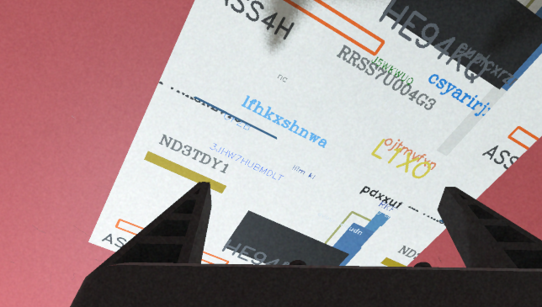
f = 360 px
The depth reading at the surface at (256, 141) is 21.3 centimeters.
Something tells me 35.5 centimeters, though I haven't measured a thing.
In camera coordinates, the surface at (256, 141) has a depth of 21.3 centimeters.
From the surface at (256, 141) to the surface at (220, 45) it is 5.9 centimeters.
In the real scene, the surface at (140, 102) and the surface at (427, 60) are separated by 15.8 centimeters, point to point.
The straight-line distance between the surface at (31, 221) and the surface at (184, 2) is 18.2 centimeters.
